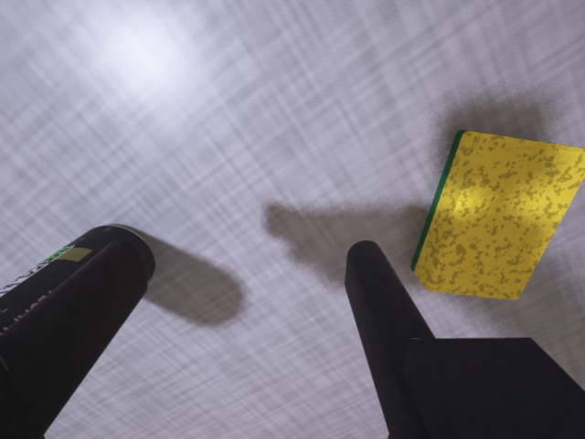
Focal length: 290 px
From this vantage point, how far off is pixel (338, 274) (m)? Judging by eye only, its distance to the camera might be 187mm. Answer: Approx. 0.216 m.
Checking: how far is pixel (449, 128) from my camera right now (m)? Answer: Approx. 0.176 m.
